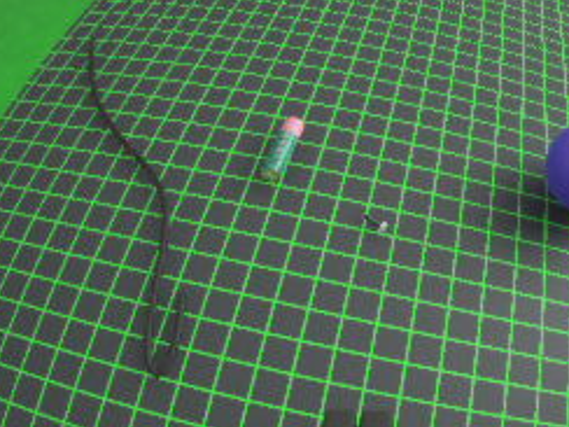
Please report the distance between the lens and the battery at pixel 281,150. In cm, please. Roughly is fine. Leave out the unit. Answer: 37
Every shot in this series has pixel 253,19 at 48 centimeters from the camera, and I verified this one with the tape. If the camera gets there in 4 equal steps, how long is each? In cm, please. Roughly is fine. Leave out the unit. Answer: 12
